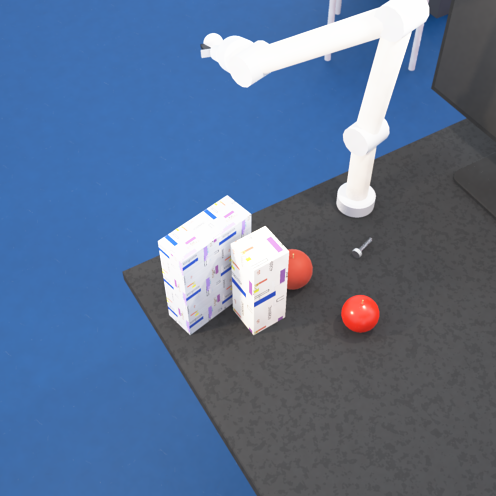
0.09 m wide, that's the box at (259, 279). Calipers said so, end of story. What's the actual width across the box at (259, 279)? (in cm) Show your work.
Actual span ≈ 9.0 cm (given)
There's nothing to calculate: the width is 9.0 cm.
